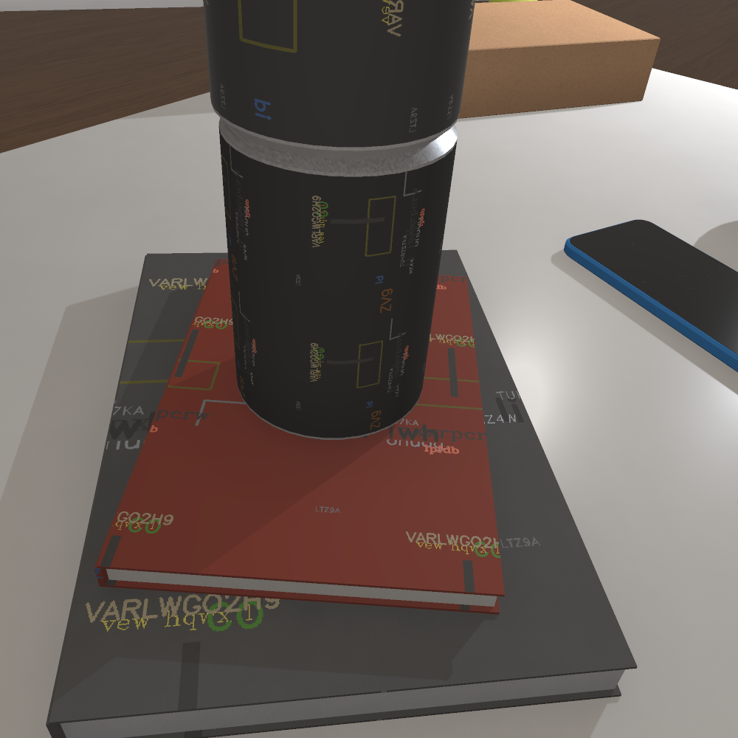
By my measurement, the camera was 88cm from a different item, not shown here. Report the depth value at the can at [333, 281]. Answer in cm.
roughly 22cm

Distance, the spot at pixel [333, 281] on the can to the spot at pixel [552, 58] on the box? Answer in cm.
roughly 49cm

